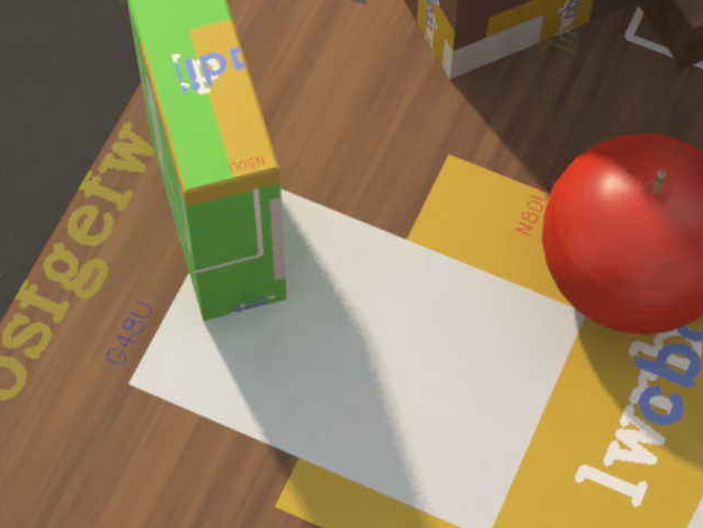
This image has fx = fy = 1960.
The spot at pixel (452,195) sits 25.7 inches from the camera.
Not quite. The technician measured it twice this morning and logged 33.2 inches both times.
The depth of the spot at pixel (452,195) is 33.2 inches.
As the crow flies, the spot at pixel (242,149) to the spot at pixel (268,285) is 3.8 inches.
